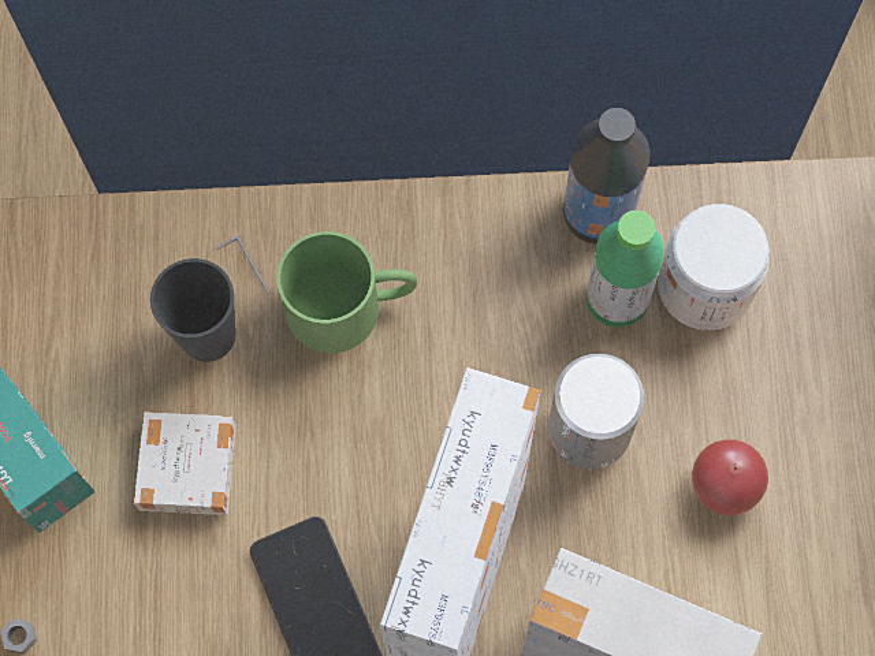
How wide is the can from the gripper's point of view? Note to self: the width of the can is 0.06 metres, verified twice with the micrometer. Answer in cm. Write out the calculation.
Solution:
Actual size = 6.0 cm (given)
So the width is 6.0 cm.
